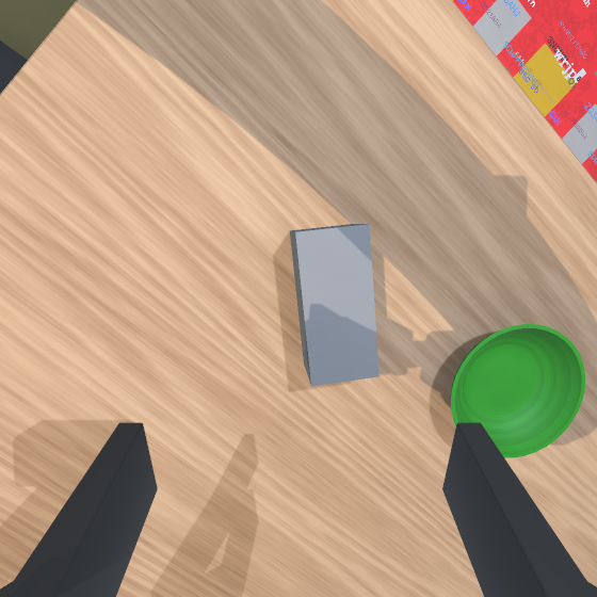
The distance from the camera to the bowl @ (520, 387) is 30.5 cm.
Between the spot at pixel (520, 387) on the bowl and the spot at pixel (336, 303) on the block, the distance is 17.9 cm.
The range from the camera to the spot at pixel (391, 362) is 29.3 cm.
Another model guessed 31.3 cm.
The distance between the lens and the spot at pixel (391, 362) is 29.3 cm.
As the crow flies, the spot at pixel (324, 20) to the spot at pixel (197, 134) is 10.7 cm.
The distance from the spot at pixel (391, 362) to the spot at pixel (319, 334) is 8.2 cm.
